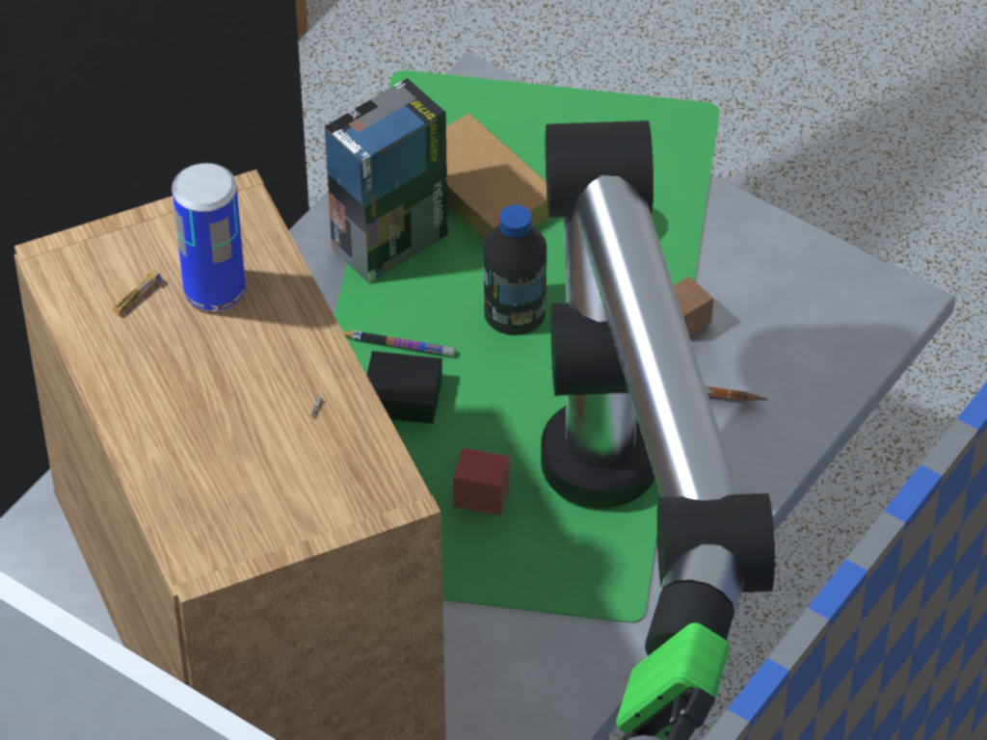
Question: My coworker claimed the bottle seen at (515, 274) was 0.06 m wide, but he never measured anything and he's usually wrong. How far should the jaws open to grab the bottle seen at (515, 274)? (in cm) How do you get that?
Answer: Distance ≈ 317.2 cm
Opposite edges: (484, 270), (546, 270)
Size in pixels = 546 - 484 = 62 px
Focal length ≈ 3320 px
True size = distance · size in pixels / focal length = 317.2 · 62 / 3320 = 5.9 cm
